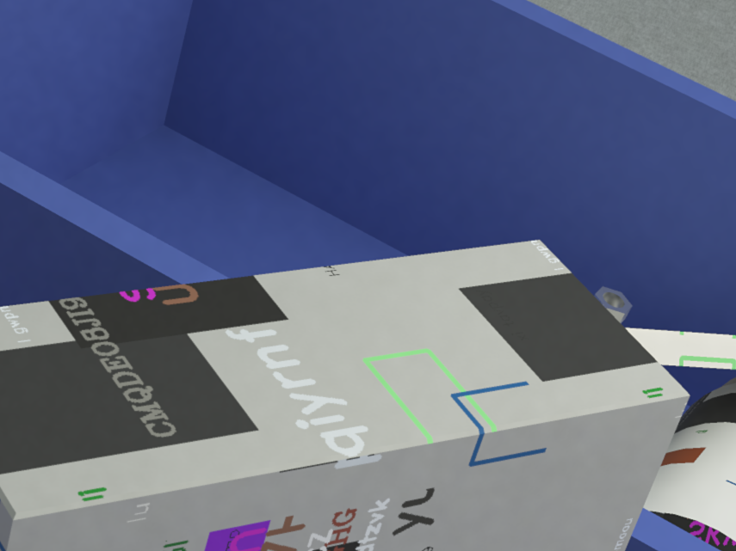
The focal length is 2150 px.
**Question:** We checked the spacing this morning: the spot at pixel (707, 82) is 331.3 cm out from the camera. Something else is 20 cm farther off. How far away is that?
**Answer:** 351.3 cm

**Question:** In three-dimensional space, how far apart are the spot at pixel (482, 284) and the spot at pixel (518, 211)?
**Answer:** 35.4 cm

